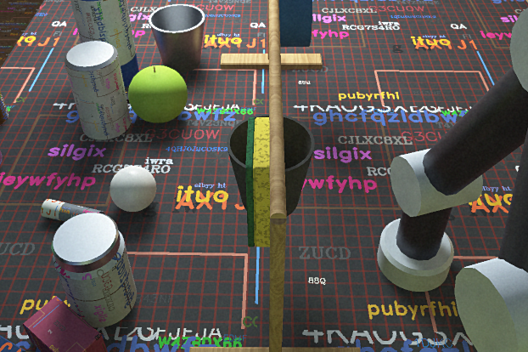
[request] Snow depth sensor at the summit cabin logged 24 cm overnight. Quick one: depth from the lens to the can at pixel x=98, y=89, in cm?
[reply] The range from the camera to the can at pixel x=98, y=89 is 71.4 cm.
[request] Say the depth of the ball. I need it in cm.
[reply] Seen from the camera, the ball lies at a depth of 64.2 cm.
